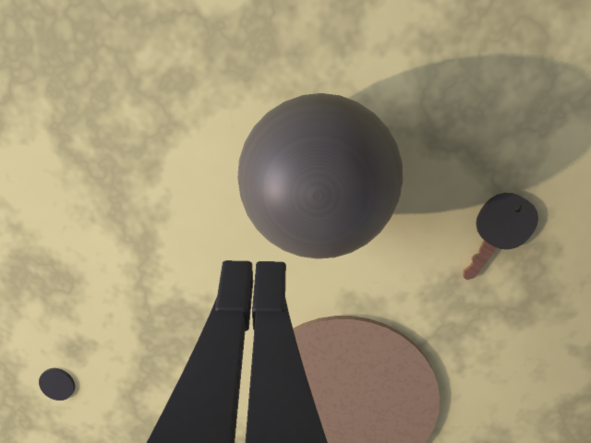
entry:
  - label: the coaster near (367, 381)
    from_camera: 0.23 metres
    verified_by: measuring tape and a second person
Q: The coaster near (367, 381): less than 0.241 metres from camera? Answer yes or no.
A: Yes
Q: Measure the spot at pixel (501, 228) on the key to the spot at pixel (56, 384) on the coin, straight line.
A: Approx. 0.232 metres
